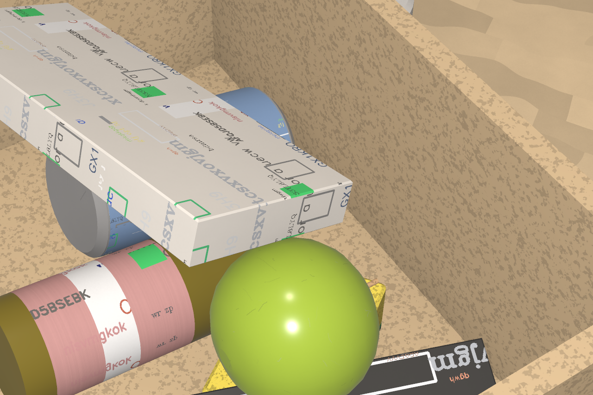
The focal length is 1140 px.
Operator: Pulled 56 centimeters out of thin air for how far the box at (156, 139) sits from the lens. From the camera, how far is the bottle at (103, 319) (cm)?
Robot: 54 centimeters
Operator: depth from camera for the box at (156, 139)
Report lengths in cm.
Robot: 51 centimeters
